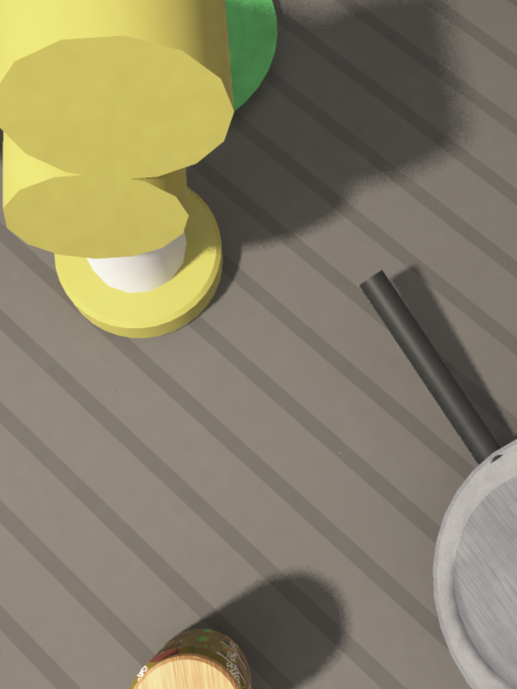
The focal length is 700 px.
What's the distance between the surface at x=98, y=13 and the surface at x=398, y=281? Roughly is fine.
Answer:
0.4 meters
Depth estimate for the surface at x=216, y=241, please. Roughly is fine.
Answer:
0.6 meters
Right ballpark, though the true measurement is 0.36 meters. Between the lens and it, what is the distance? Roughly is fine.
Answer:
0.36 meters
